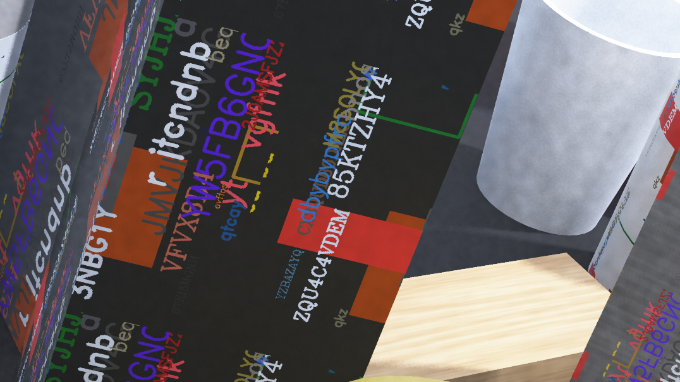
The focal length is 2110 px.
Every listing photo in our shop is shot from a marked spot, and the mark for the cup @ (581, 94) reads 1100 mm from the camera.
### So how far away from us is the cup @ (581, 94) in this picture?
1100 mm.

